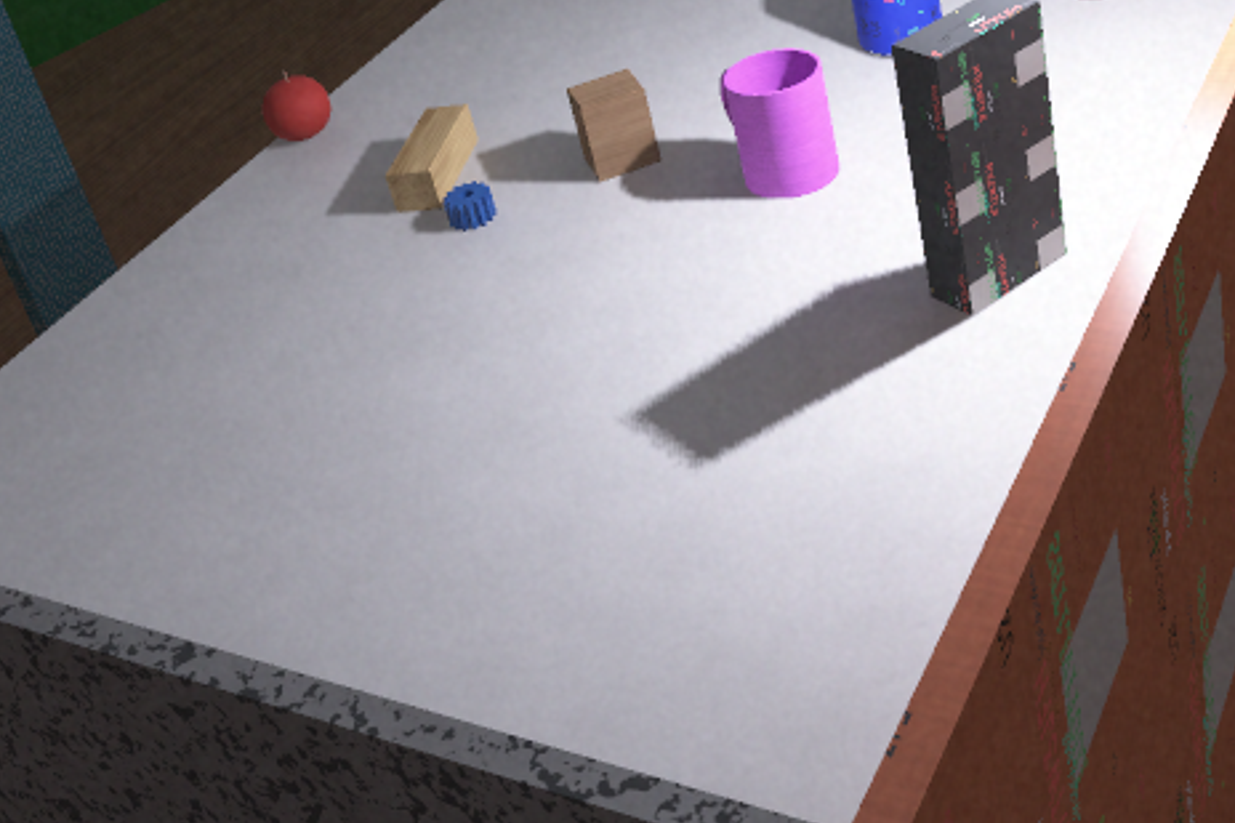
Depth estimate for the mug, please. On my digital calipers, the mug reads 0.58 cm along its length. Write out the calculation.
0.58 cm can't be right, so I'll go by the picture.
Real size ~ 11.8 cm
Endpoints: (765, 51), (794, 195)
Size in pixels = sqrt((794 - 765)**2 + (195 - 51)**2) = 147 px
Focal length ~ 1710 px
Depth = focal length * real size / size in pixels = 1710 * 11.8 / 147 = 137.3 cm
